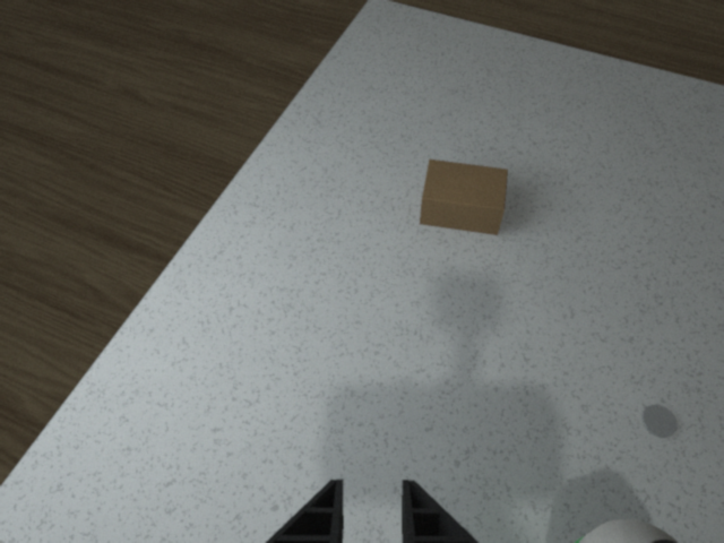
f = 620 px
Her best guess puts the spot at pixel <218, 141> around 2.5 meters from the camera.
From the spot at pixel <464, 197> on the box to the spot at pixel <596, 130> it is 0.186 meters.
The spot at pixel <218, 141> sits 1.92 meters from the camera.
